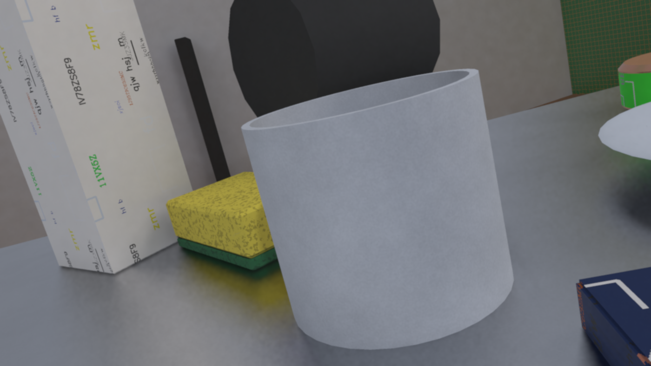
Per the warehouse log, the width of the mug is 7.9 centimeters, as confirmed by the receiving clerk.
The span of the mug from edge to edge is 7.9 centimeters.
